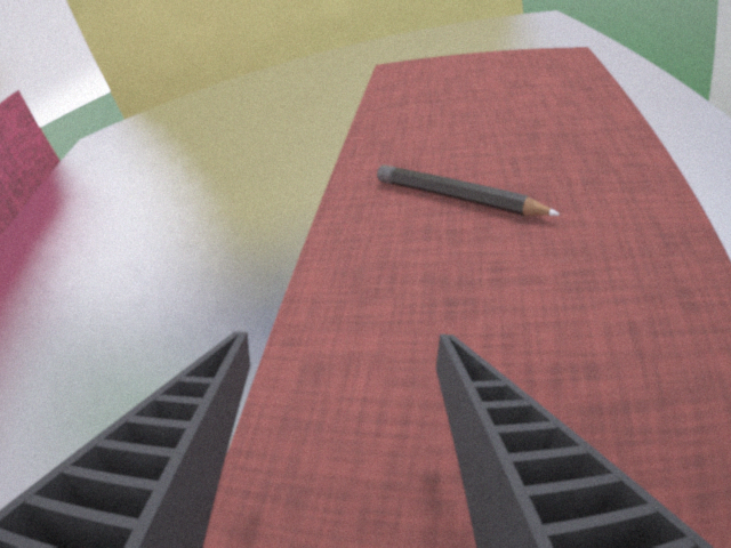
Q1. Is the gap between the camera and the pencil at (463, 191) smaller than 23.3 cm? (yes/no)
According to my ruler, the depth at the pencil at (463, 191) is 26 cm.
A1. No.

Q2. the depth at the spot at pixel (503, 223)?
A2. Approximately 24.6 cm.

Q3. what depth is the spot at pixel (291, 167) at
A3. Approximately 34.9 cm.

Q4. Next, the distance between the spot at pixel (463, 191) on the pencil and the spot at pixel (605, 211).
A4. Approximately 8.6 cm.

